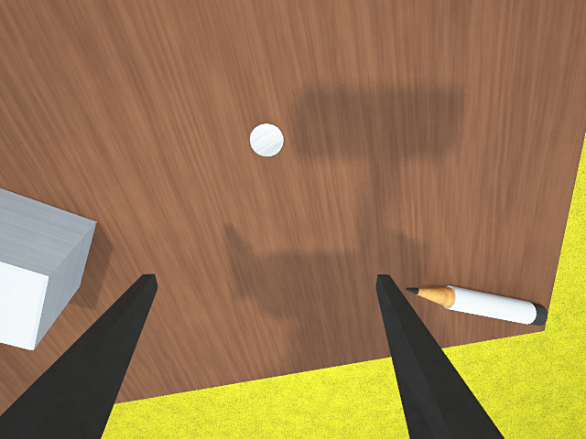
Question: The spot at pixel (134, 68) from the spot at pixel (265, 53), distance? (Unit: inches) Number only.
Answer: 2.6

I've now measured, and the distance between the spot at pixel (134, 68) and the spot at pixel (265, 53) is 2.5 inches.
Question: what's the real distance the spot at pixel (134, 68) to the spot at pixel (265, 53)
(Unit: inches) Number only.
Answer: 2.5

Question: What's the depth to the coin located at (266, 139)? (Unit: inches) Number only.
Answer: 7.5

